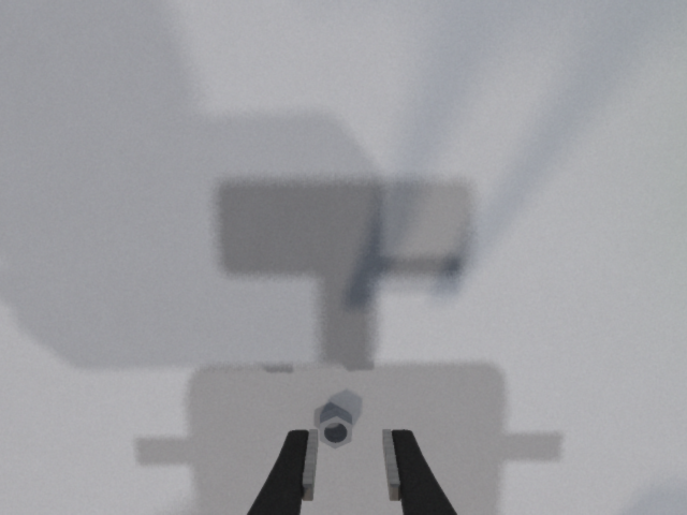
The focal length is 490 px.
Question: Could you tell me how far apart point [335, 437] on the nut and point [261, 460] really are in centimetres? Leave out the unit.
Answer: 2.5

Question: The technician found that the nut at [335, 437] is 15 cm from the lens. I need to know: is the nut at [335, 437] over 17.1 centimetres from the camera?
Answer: Nope

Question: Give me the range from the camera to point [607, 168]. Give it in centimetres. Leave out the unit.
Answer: 13.4

